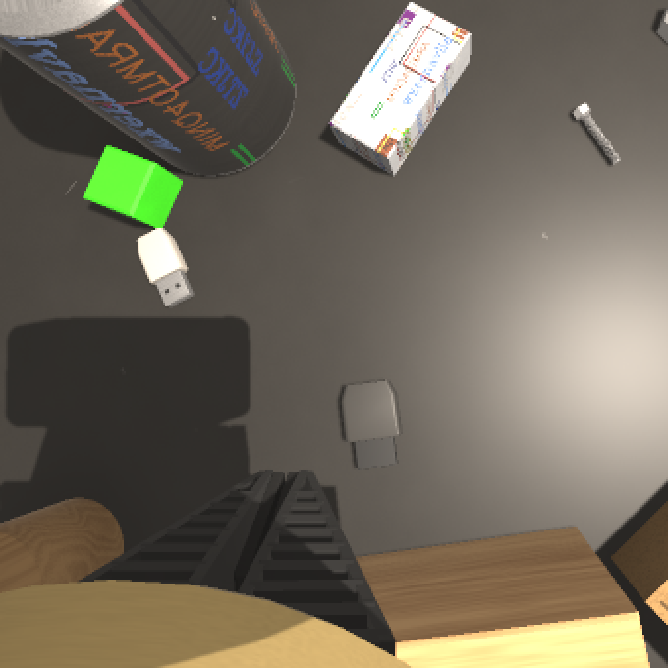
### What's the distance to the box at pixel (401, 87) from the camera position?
Roughly 8 inches.

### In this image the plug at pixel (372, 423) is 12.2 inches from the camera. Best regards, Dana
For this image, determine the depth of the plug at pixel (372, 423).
12.2 inches.

